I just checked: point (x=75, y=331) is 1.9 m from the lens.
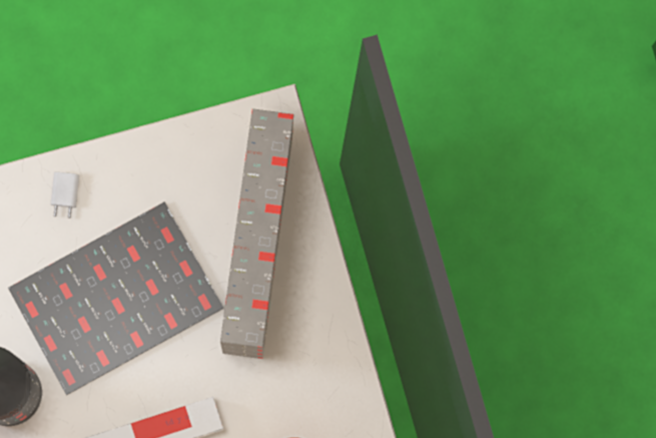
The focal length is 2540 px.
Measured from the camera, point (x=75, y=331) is 1.9 m away.
